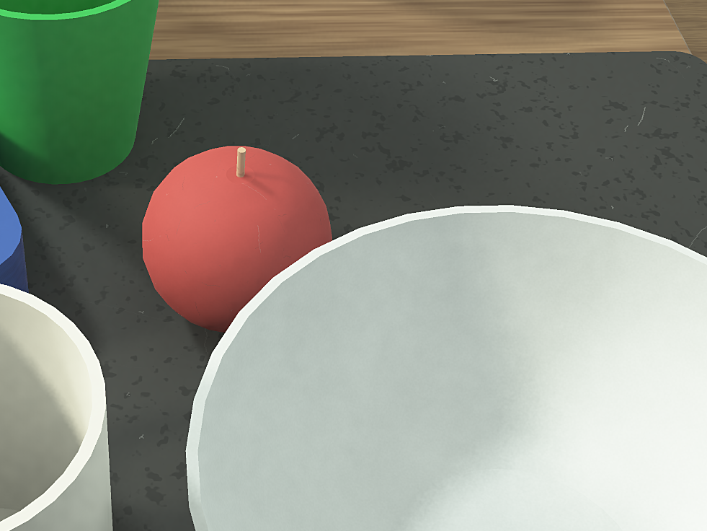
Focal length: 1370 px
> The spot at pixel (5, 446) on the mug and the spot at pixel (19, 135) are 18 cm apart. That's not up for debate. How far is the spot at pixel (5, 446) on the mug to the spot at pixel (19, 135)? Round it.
18 cm.
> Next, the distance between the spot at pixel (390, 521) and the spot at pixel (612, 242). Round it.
14 cm.
